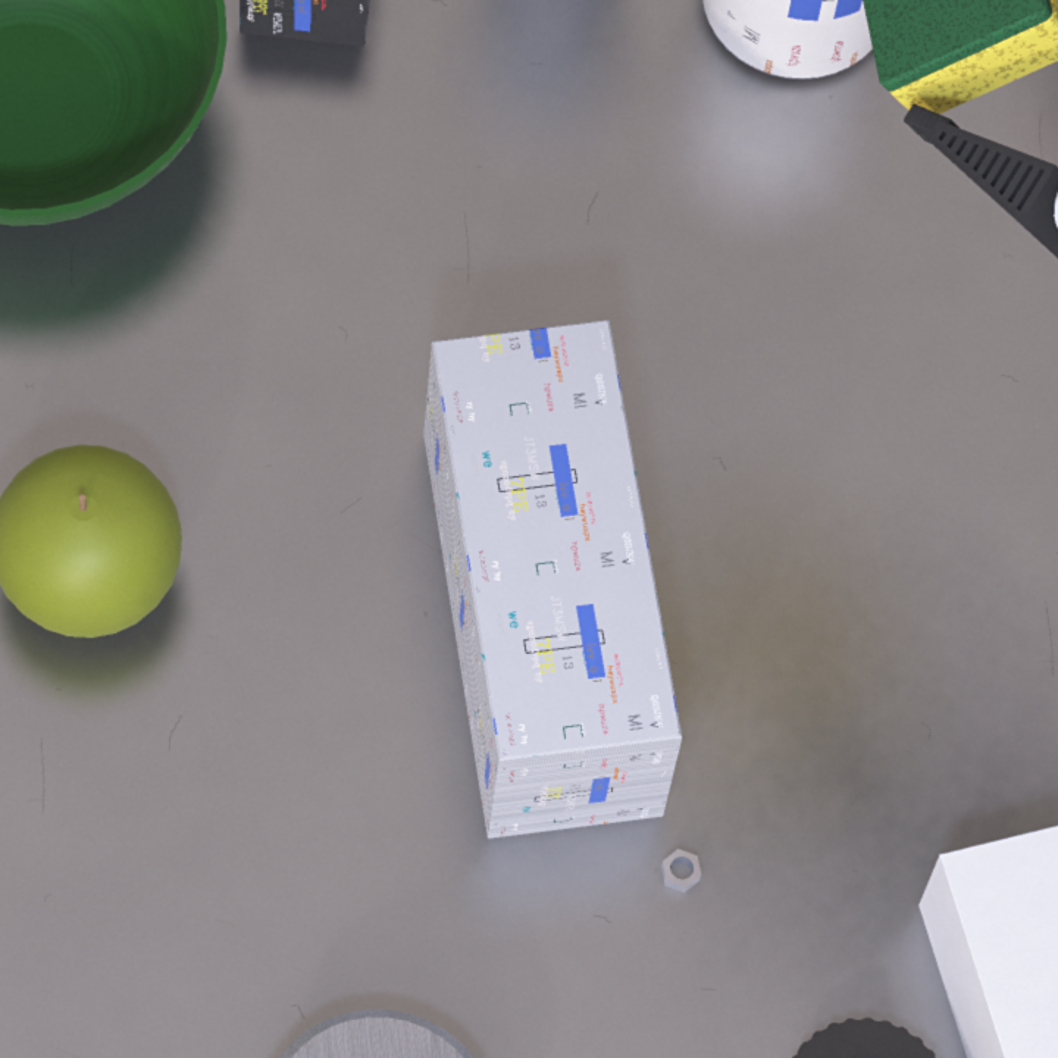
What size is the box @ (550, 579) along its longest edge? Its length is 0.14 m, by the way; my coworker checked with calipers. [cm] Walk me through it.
Real size ≈ 14.0 cm, as given
There's nothing to calculate: the length is 14.0 cm.
